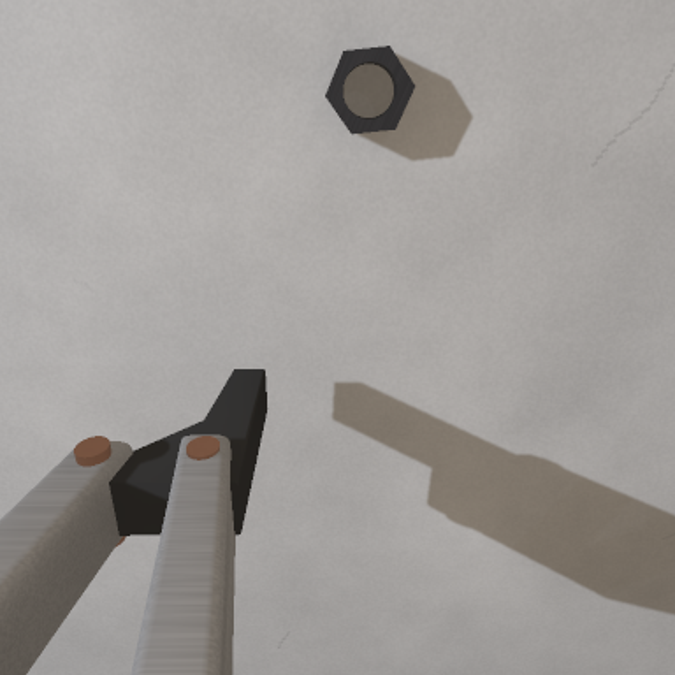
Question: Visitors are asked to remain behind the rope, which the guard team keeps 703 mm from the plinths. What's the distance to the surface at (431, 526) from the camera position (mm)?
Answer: 130 mm

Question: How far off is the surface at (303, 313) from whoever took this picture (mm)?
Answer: 107 mm

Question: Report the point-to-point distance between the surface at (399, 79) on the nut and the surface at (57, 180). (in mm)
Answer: 65 mm

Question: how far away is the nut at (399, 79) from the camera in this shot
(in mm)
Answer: 82 mm

